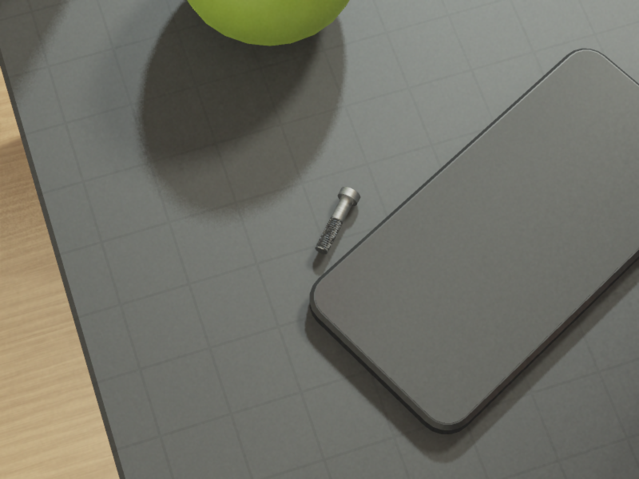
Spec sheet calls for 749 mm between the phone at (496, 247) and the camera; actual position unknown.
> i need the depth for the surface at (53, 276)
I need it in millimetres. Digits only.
1554
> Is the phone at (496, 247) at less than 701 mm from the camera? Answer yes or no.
Yes
